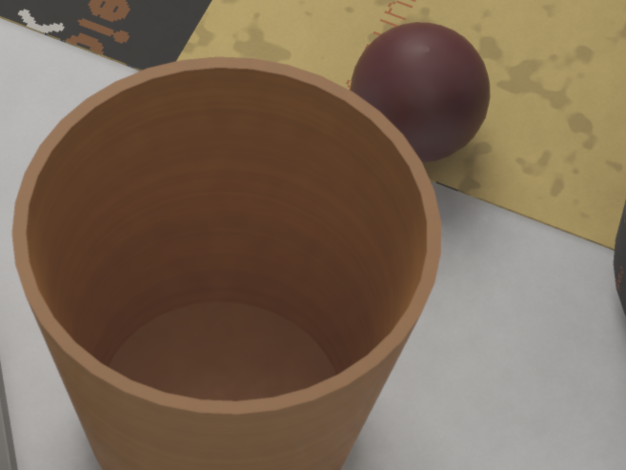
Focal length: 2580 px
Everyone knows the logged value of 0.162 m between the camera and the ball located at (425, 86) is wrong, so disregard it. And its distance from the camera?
~0.624 m
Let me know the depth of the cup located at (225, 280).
~0.616 m
